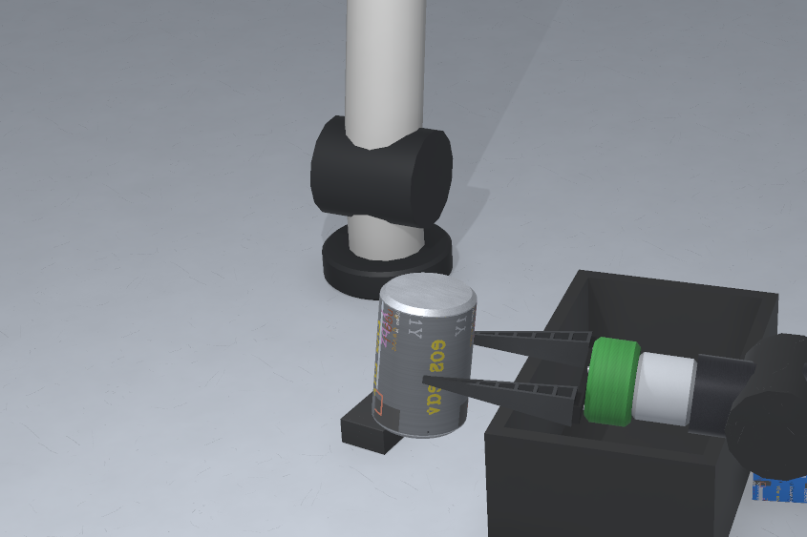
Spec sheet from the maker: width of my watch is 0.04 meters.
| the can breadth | 0.07 meters |
